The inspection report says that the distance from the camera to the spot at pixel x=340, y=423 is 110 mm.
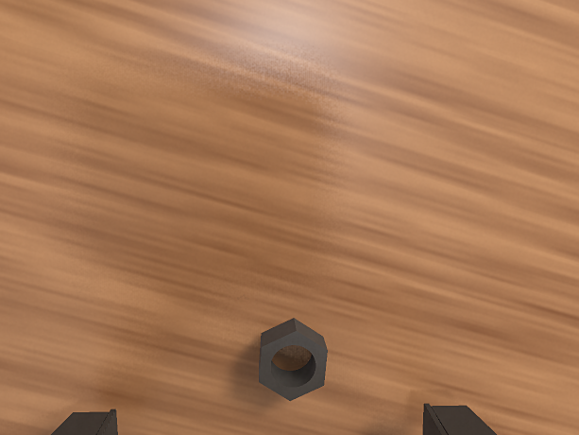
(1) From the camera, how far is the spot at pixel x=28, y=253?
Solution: about 99 mm
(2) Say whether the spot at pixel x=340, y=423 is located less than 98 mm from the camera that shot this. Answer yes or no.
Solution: no
